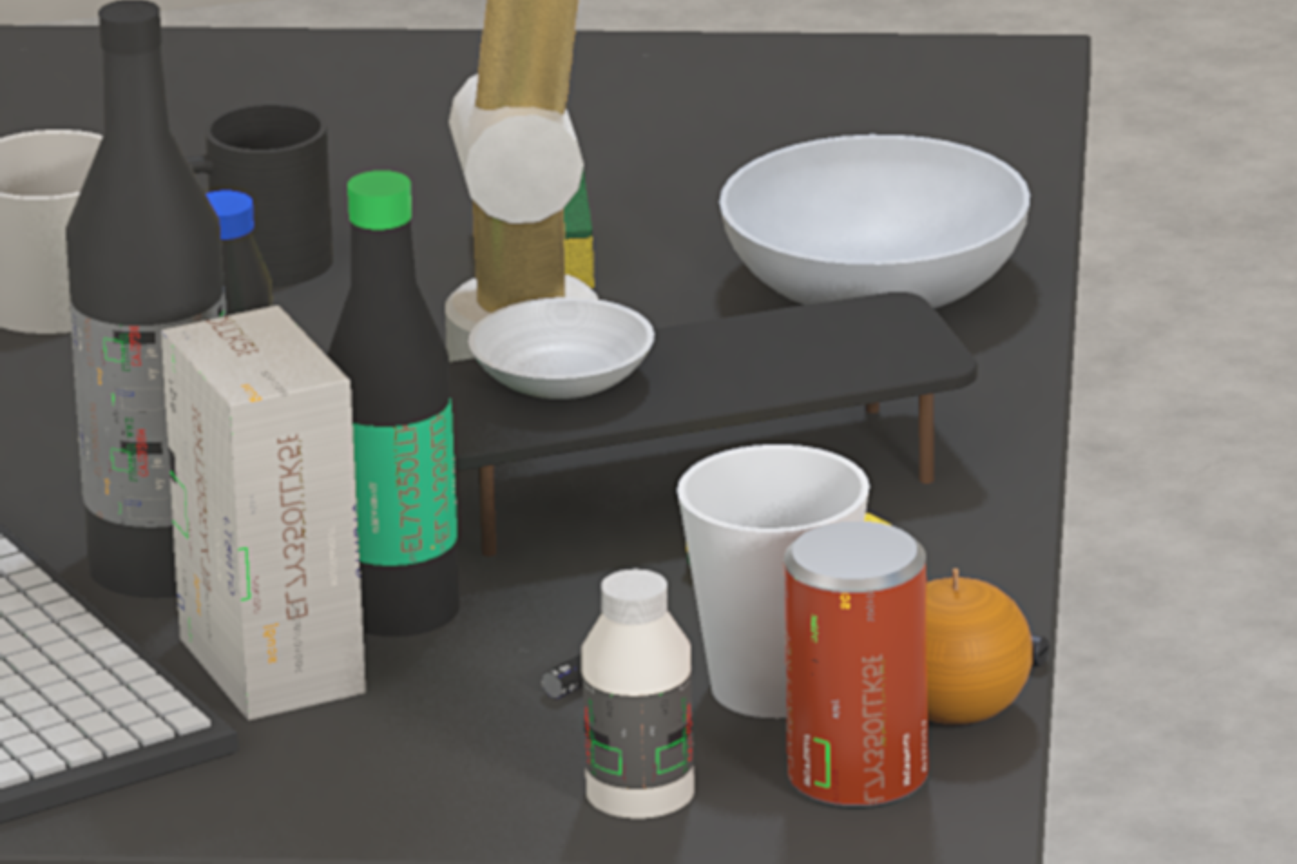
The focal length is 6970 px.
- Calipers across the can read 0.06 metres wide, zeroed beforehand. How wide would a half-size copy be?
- 0.03 metres
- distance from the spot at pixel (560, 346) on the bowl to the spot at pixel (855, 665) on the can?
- around 0.37 metres
